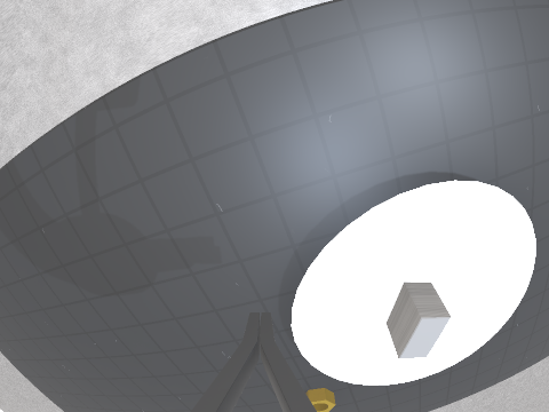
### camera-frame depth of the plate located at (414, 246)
218 millimetres.

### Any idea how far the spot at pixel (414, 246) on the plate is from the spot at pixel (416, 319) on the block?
55 millimetres.

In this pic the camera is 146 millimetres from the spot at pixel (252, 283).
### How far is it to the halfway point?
73 millimetres.

